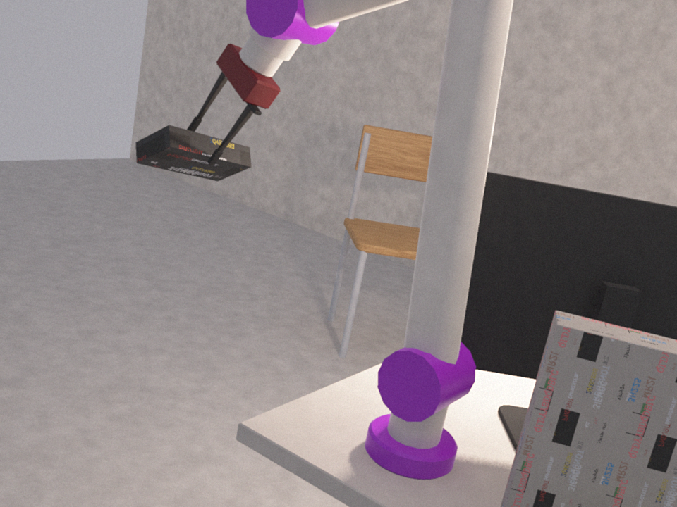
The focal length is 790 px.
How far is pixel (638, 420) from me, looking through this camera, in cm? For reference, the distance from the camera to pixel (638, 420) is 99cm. That's given as 99cm.
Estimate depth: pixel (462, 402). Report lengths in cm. 146.5cm from the camera.
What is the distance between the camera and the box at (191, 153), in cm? The camera is 136.2cm from the box at (191, 153).
